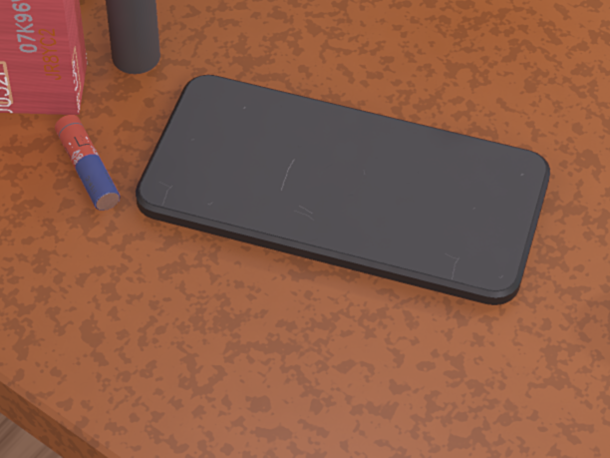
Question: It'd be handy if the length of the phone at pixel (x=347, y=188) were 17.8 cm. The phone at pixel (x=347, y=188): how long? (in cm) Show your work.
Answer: Distance from the camera ~ 67.3 cm
Endpoints: (160, 138), (534, 233)
Span in pixels = sqrt((534 - 160)**2 + (233 - 138)**2) = 386 px
Focal length ~ 1730 px
Real span = distance from the camera * span in pixels / focal length = 67.3 * 386 / 1730 = 15.0 cm
